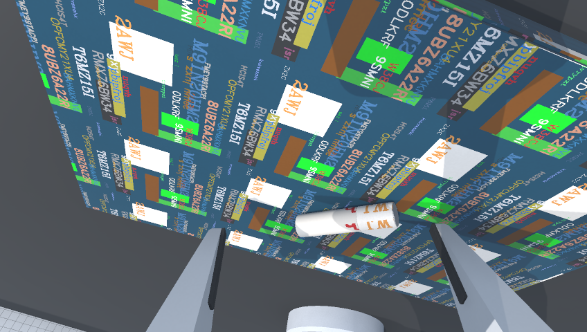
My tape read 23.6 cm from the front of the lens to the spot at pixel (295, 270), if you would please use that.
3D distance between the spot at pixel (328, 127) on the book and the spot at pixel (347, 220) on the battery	4.5 cm
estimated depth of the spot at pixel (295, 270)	23.6 cm
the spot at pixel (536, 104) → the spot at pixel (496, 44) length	2.4 cm
